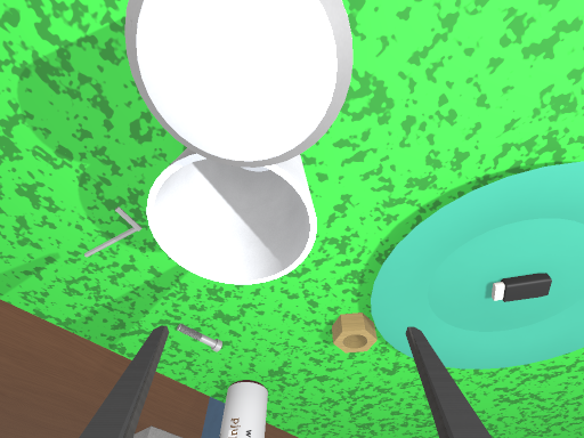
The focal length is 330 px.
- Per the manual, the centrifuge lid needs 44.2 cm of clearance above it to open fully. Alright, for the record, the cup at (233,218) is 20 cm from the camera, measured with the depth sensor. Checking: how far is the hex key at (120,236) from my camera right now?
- 27.8 cm.
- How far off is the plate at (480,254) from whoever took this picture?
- 28.1 cm.
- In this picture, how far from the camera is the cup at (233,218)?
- 20 cm.
